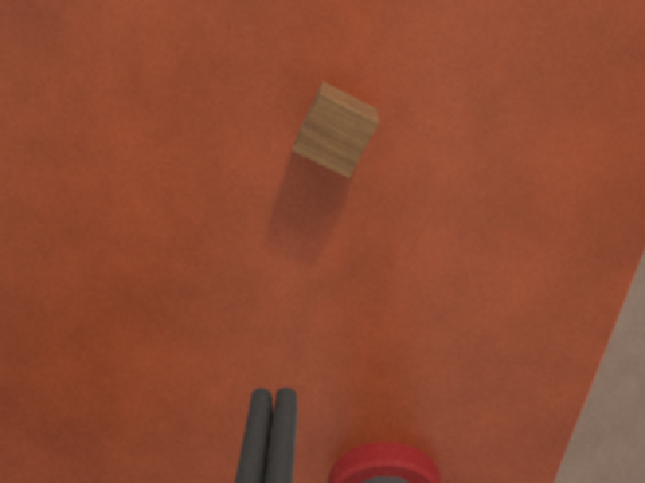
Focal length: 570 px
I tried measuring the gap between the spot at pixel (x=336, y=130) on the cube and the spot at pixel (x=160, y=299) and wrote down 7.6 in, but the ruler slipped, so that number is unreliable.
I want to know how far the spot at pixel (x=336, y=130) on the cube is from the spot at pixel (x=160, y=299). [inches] About 6.9 in.
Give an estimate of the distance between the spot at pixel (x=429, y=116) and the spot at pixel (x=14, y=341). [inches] Close to 12.8 in.
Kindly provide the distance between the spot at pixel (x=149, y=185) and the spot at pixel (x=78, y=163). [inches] 1.7 in
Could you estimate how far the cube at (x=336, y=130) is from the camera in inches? 11.5 in, roughly.
